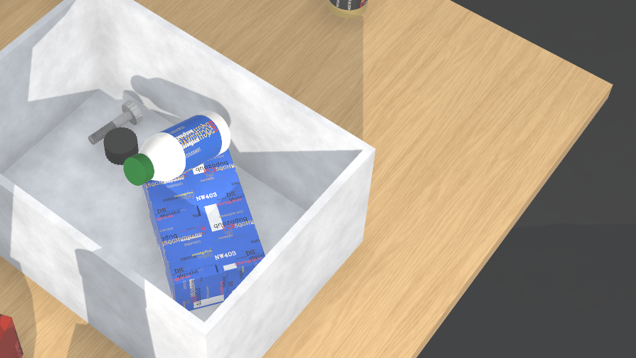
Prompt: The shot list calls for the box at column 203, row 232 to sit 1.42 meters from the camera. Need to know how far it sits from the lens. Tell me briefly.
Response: 1.22 meters.

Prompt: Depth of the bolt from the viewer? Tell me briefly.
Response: Approximately 1.37 meters.

